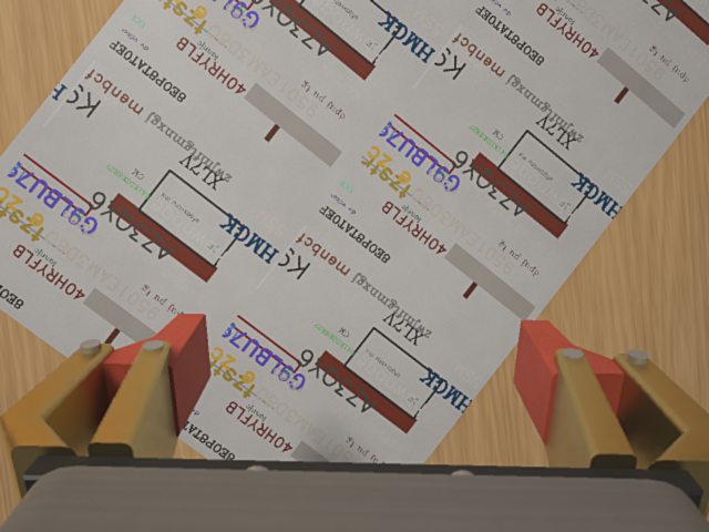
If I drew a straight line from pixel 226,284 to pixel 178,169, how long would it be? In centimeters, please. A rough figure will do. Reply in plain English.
I get 5 cm.
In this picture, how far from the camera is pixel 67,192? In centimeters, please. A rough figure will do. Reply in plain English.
It's roughly 22 cm from the lens.
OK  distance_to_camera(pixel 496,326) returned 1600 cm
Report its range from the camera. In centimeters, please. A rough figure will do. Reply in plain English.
It looks closer to 23 cm, so I'd double-check that 1600 cm.
